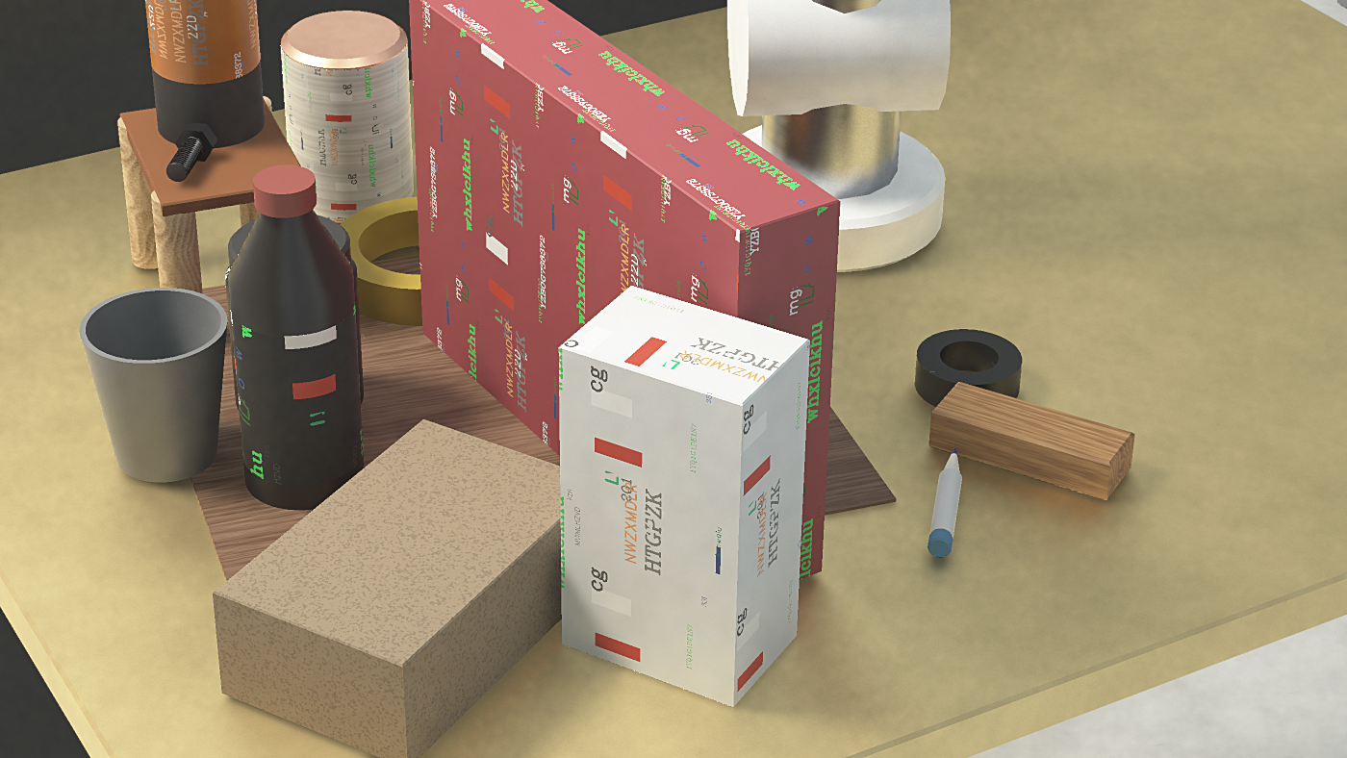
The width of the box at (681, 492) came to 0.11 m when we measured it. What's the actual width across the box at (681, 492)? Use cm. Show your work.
True size ~ 11.0 cm, as given
No estimate is needed, so the answer is 11.0 cm.
